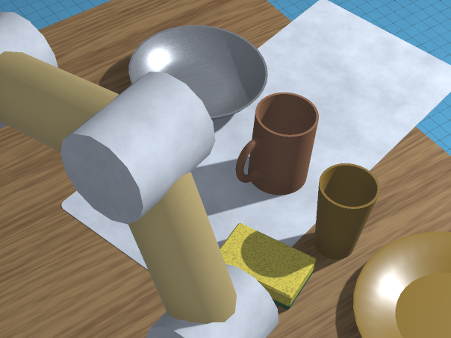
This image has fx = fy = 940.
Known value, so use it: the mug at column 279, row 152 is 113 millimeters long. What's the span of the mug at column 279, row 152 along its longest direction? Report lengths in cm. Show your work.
True span = 11.3 cm, as given
No estimate is needed, so the answer is 11.3 cm.
